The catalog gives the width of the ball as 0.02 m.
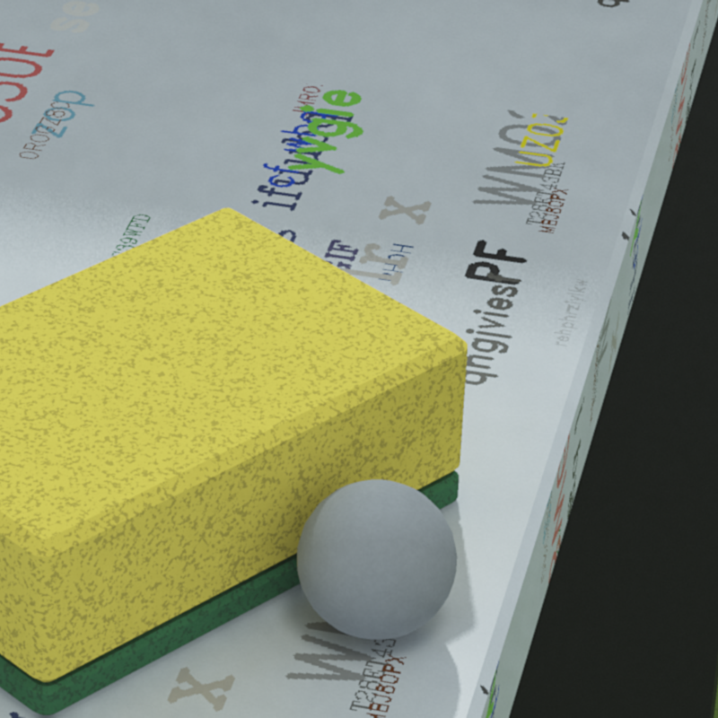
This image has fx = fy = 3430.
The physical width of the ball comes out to 0.02 m.
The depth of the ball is 0.427 m.
